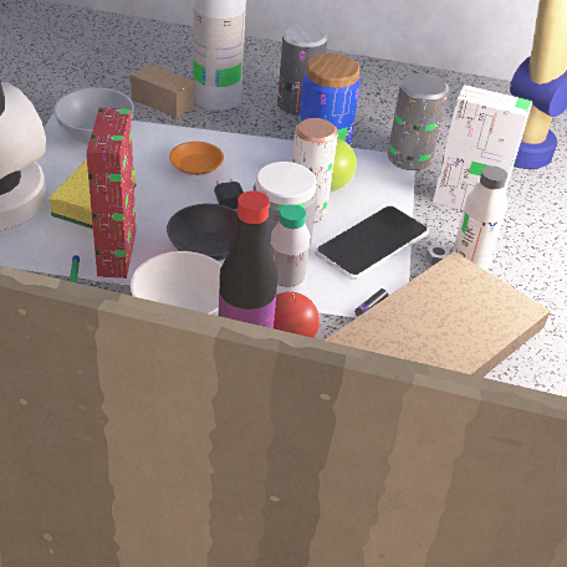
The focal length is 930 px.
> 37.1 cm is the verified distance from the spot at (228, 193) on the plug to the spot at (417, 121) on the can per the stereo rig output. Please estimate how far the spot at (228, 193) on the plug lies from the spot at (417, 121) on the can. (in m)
0.371 m
